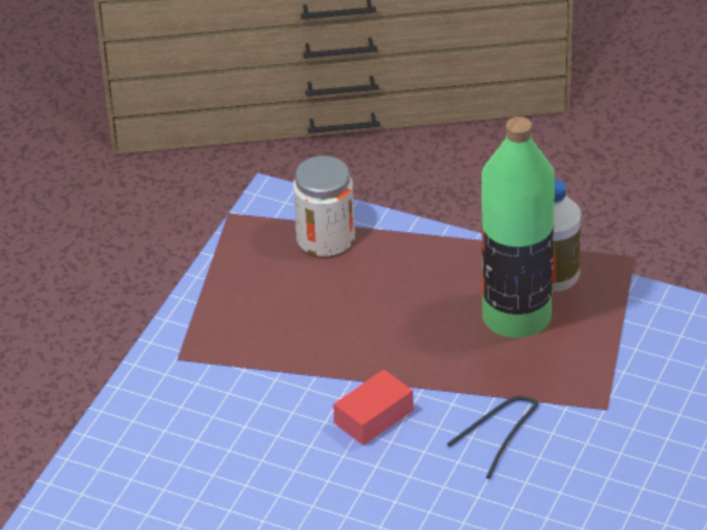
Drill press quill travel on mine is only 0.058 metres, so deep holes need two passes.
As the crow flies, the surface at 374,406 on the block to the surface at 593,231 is 1.59 metres.
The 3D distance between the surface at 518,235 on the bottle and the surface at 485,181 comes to 0.08 metres.
